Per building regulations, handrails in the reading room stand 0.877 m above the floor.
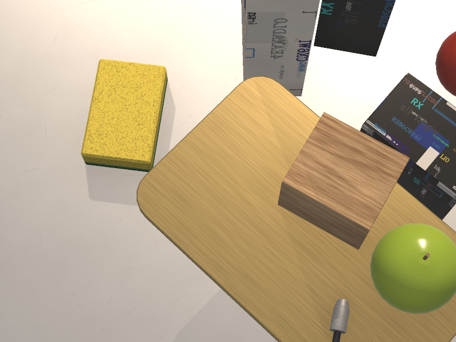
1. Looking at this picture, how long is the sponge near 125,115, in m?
~0.097 m
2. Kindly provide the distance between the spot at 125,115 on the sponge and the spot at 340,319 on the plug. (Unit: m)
~0.267 m
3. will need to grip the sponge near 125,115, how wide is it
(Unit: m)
~0.063 m
